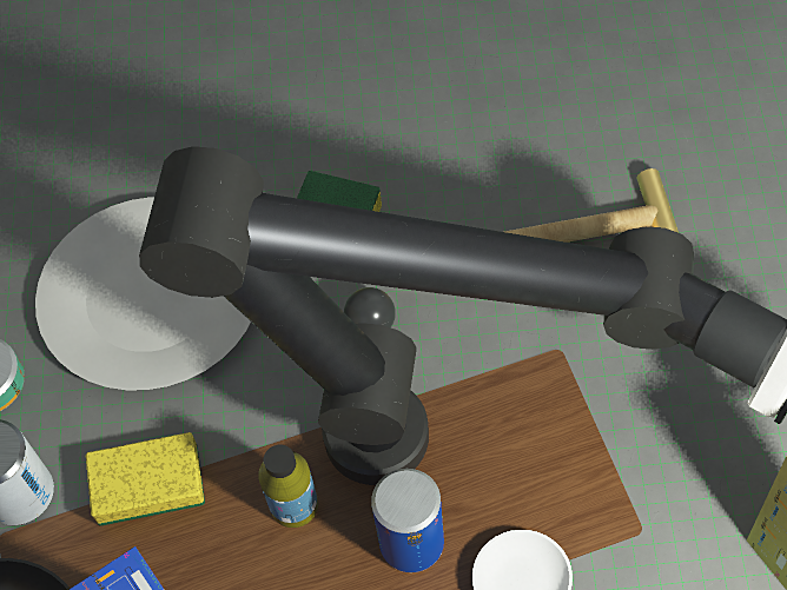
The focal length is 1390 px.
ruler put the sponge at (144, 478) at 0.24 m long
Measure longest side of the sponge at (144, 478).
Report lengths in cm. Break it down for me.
Real span = 24.0 cm (your figure)
So the length is 24.0 cm.
